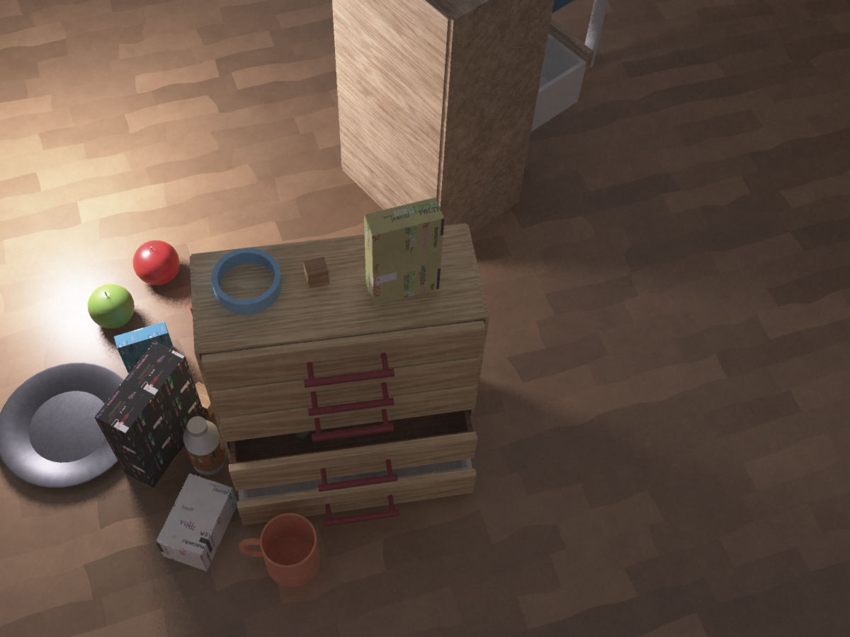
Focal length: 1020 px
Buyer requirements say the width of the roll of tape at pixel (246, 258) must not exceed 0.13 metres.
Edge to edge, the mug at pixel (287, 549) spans 0.11 metres.
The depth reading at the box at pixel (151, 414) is 1.54 metres.
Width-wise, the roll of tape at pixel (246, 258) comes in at 0.09 metres.
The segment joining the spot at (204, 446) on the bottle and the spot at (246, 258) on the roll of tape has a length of 0.37 metres.
